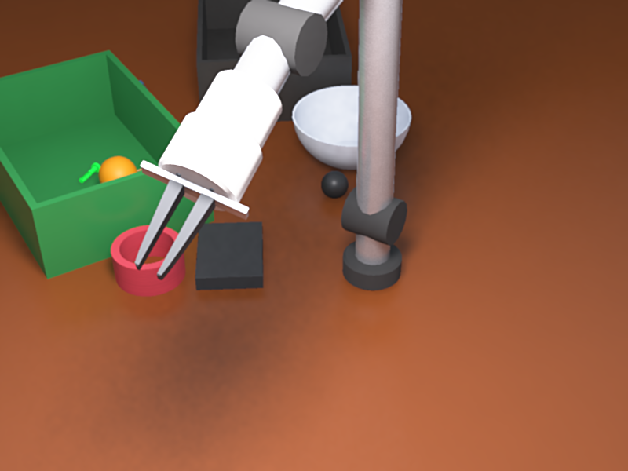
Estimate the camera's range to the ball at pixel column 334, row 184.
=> 145.2 centimeters
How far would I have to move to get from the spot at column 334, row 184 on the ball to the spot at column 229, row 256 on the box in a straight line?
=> 21.9 centimeters
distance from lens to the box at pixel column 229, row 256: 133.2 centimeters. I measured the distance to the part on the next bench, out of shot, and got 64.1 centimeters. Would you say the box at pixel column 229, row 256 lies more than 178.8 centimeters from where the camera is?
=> No
